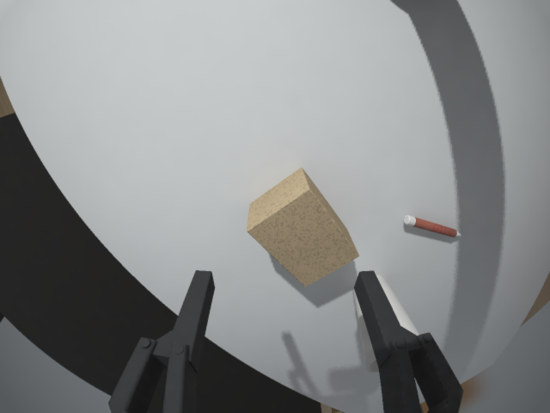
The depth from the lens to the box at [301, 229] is 17.8cm.
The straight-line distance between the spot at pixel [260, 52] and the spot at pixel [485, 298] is 56.4cm.
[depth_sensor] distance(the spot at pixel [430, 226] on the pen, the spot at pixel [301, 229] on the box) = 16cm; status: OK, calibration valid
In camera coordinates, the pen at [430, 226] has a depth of 22.8cm.
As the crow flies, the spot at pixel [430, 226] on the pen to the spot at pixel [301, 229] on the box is 16cm.
